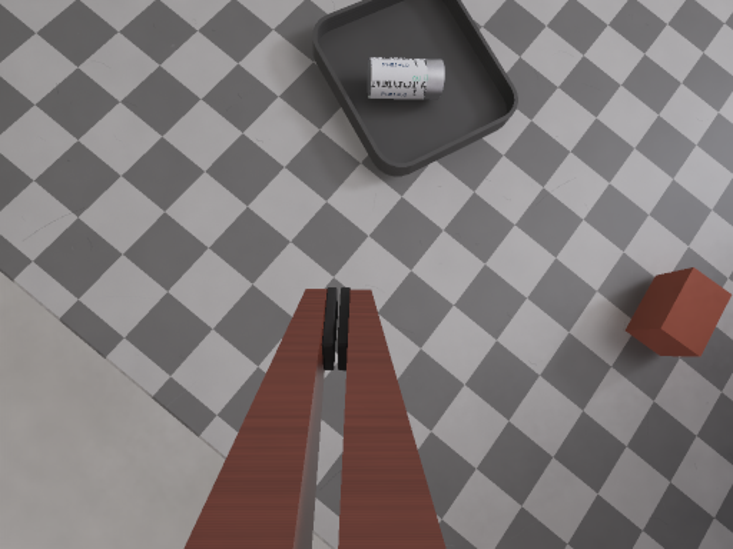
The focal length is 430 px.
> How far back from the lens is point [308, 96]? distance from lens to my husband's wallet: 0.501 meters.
0.309 meters
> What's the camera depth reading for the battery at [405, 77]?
0.289 meters
